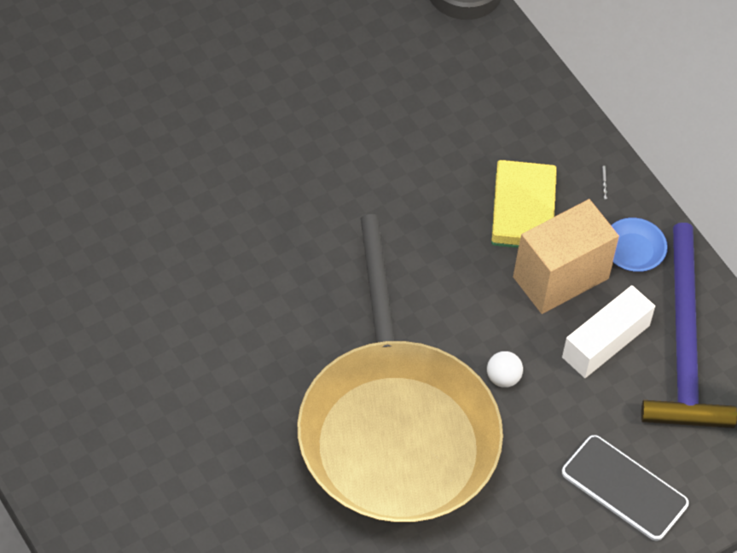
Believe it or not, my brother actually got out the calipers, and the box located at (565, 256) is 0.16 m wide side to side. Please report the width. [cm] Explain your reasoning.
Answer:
Physical size ≈ 16.0 cm (your figure)
There's nothing to calculate: the width is 16.0 cm.
